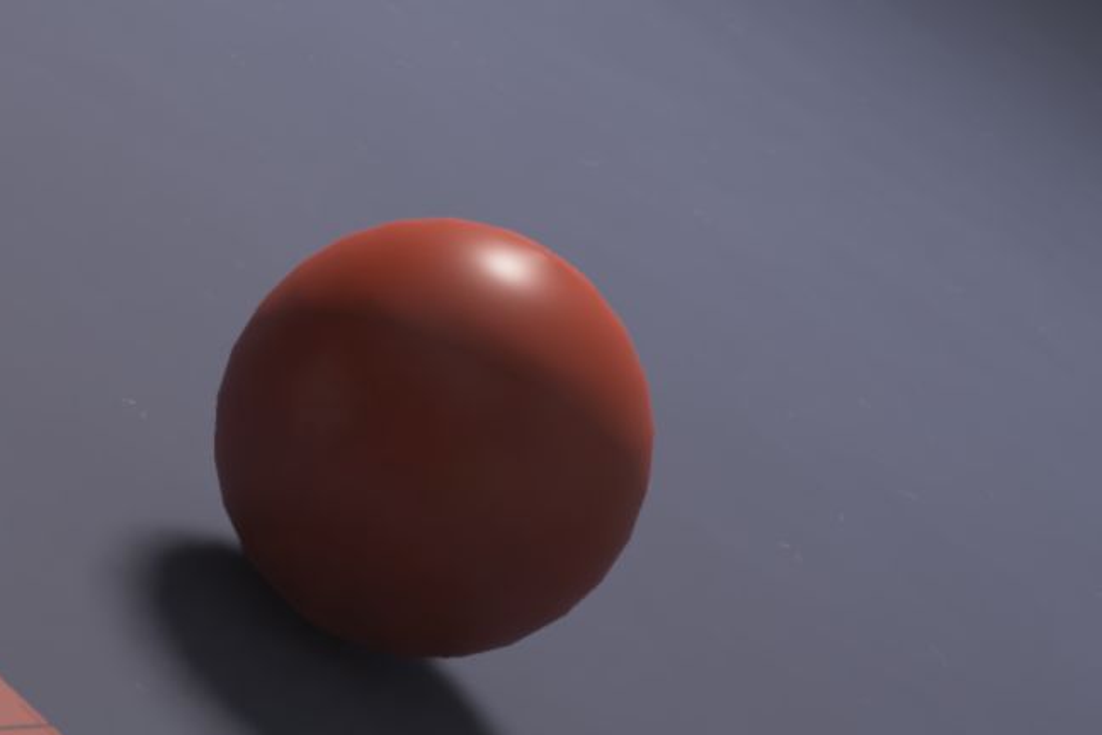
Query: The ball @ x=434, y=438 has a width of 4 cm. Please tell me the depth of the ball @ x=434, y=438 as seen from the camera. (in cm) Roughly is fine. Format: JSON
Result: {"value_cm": 32}
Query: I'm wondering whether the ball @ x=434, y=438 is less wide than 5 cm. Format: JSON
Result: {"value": true}
